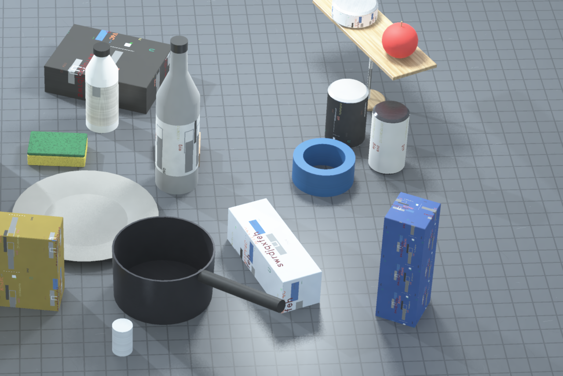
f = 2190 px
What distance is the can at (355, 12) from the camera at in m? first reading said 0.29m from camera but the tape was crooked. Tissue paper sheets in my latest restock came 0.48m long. 4m
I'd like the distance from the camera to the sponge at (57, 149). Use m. 3.9m
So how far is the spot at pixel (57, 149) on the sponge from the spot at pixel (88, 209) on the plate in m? 0.16m
